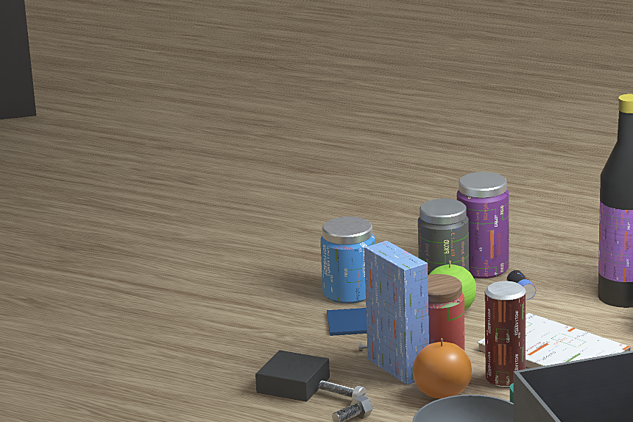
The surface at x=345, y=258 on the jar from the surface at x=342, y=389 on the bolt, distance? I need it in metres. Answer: It's about 0.29 meters.
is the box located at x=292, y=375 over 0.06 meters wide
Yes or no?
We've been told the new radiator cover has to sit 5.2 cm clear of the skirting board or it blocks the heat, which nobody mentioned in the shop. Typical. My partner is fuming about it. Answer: yes
